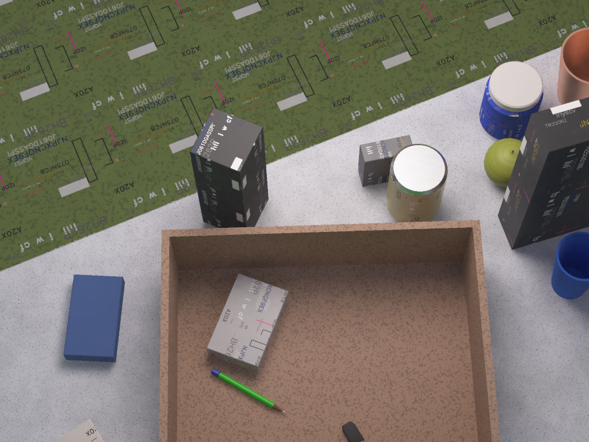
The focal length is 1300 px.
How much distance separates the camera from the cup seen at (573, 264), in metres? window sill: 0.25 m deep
1.72
